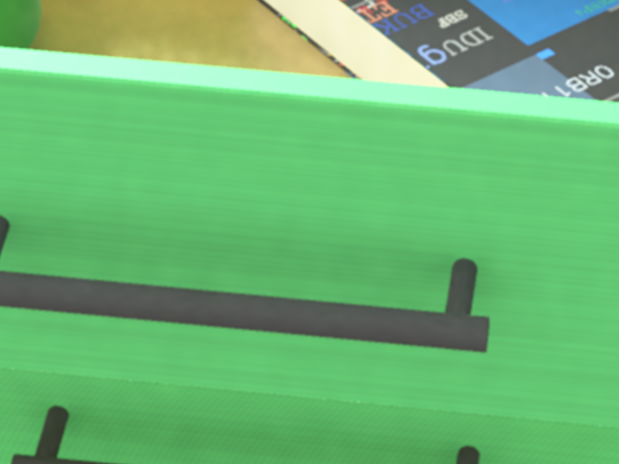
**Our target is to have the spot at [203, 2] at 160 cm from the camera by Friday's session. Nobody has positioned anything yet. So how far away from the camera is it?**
118.9 cm

